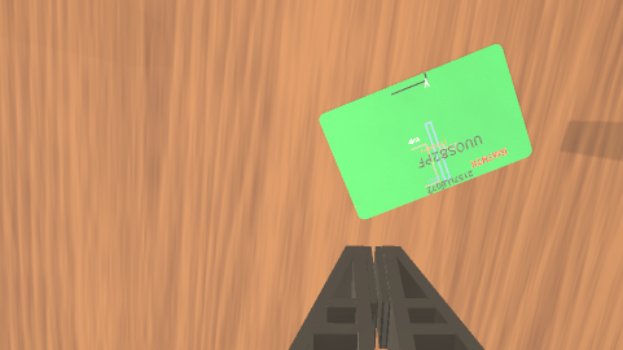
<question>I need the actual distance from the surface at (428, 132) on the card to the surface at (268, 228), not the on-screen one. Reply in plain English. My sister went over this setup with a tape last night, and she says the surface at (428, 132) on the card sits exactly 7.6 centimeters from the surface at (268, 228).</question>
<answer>You said it's 7.6 centimeters.</answer>
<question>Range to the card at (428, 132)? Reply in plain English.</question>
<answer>That's 19.2 centimeters.</answer>
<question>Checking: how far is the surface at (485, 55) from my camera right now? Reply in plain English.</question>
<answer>The depth is 18.4 centimeters.</answer>
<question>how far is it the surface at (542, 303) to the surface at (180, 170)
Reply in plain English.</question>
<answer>It comes to 16.6 centimeters.</answer>
